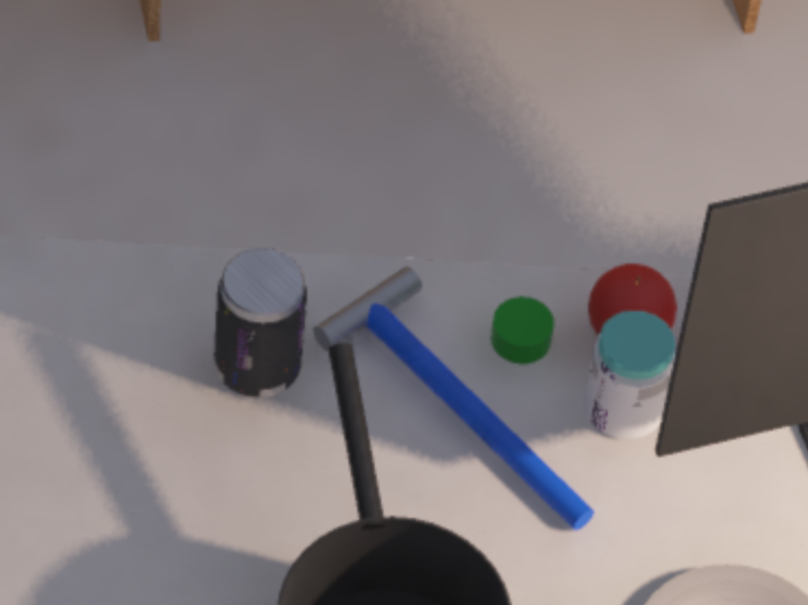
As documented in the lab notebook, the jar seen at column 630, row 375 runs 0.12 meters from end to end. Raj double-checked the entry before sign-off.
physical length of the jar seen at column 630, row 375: 0.12 meters.
